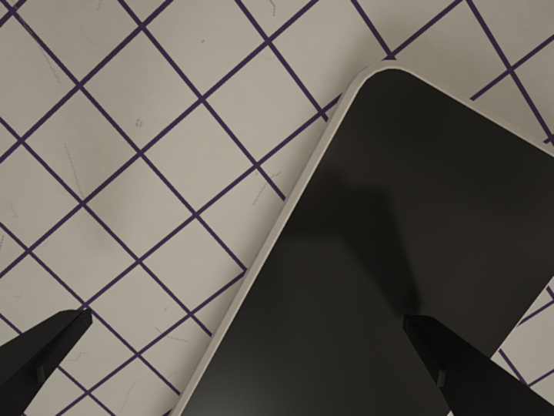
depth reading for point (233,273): 103 millimetres
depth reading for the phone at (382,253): 93 millimetres
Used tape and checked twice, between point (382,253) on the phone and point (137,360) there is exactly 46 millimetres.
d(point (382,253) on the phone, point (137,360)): 46 millimetres
